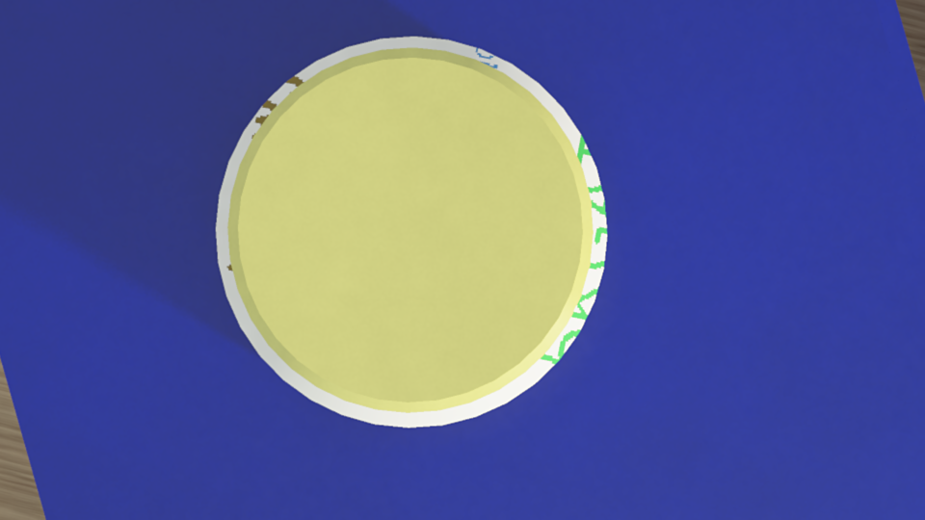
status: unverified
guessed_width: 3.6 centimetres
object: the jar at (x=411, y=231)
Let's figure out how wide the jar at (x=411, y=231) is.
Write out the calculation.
Distance ≈ 108.7 cm
Endpoints: (223, 278), (600, 184)
Apparent span = √((600 − 223)² + (278 − 184)²) = 389 px
Focal length ≈ 5740 px
Physical span = distance × apparent span ÷ focal length = 108.7 × 389 ÷ 5740 = 7.4 cm
